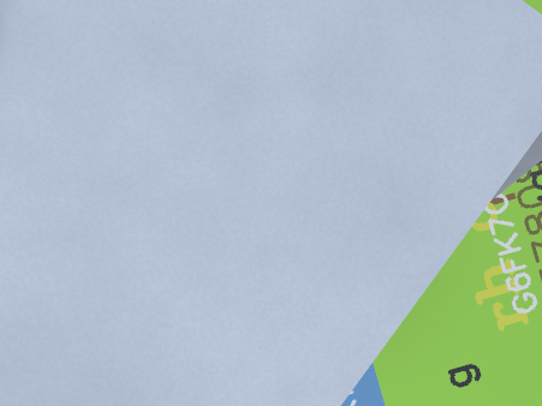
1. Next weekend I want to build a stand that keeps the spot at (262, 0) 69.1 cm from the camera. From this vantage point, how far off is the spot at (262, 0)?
57.7 cm.
